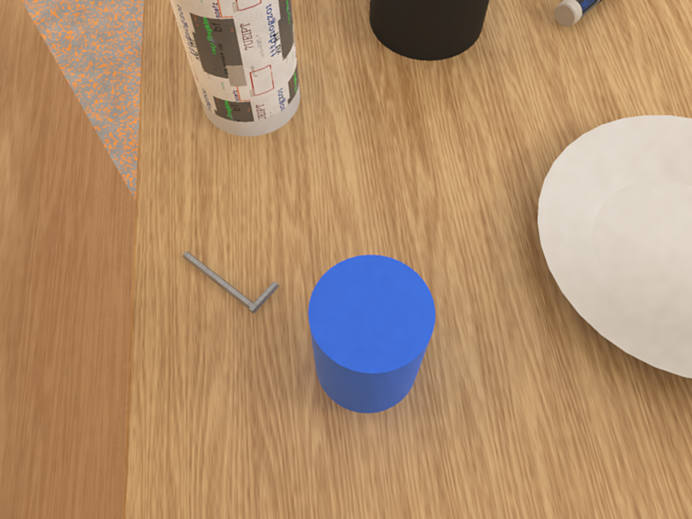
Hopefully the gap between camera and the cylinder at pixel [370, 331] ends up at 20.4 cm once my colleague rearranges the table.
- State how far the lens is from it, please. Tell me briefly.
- 27.4 cm from the camera.
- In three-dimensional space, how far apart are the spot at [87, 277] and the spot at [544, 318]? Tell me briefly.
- About 46.1 cm apart.
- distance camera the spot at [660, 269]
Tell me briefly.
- It's 36.7 cm away.
